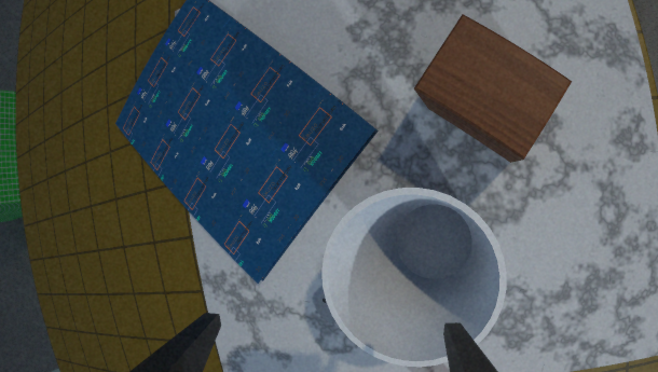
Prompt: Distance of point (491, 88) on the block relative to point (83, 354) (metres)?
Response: 0.548 m

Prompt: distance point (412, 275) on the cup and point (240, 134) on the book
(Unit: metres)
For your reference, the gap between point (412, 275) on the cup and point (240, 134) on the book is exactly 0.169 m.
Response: 0.169 m

